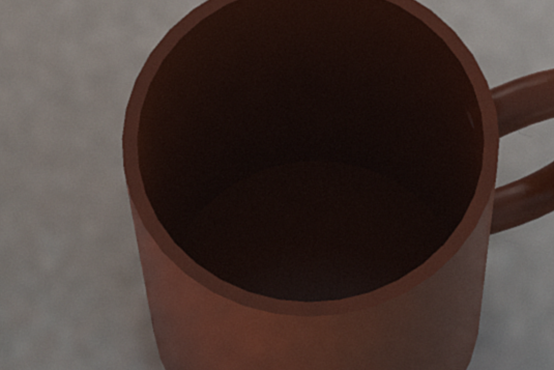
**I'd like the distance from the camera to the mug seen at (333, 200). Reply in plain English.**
The mug seen at (333, 200) has a depth from the camera of 0.668 meters.

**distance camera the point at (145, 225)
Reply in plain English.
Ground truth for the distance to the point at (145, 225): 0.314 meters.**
The camera sees the point at (145, 225) at a depth of 0.314 meters.

